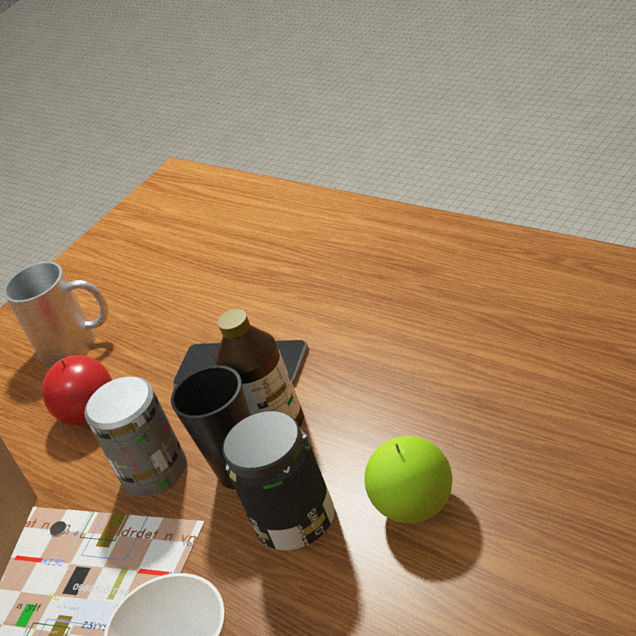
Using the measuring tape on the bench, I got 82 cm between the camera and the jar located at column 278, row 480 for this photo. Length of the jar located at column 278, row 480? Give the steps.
Depth ≈ 82.0 cm (from the question)
Endpoints: (251, 415), (303, 546)
Apparent span = √((303 - 251)² + (546 - 415)²) = 141 px
Focal length ≈ 1230 px
Physical span = depth · apparent span / focal length = 82.0 · 141 / 1230 = 9.4 cm
